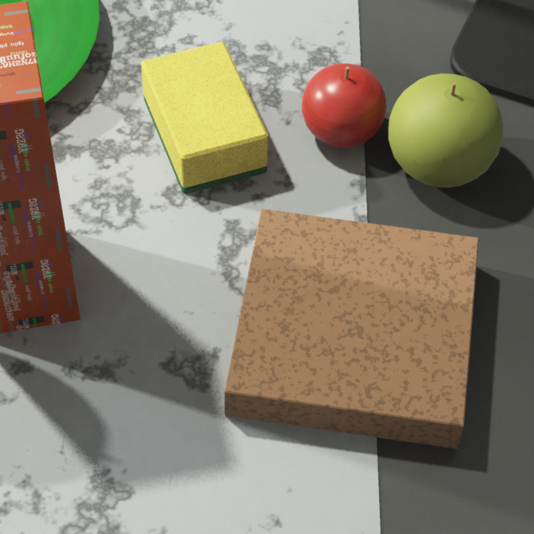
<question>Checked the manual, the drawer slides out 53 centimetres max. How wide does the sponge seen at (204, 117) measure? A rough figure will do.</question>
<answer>7 centimetres.</answer>
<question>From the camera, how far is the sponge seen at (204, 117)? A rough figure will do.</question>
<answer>95 centimetres.</answer>
